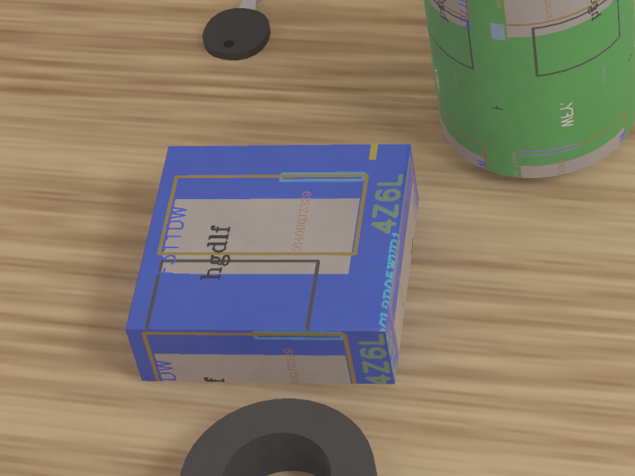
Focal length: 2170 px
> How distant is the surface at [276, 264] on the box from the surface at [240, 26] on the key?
14.2 centimeters.
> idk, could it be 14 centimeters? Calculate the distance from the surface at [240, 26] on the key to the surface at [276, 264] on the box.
14.2 centimeters.
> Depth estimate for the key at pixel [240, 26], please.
78.6 centimeters.
